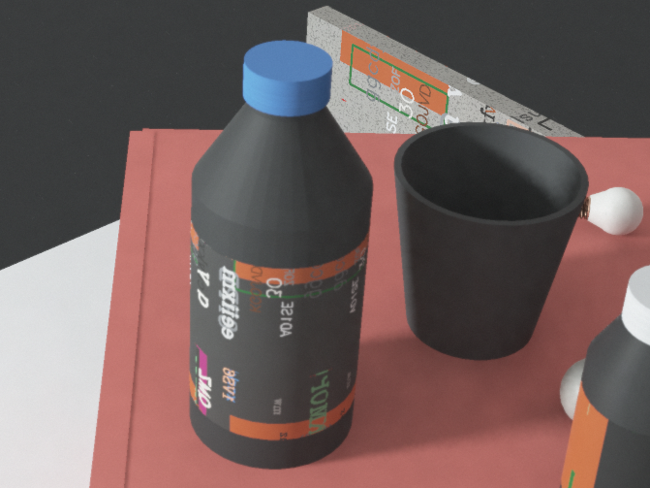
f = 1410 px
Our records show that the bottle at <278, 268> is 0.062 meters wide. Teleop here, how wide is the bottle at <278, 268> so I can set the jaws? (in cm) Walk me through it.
Physical size ≈ 6.2 cm (your figure)
No estimate is needed, so the answer is 6.2 cm.
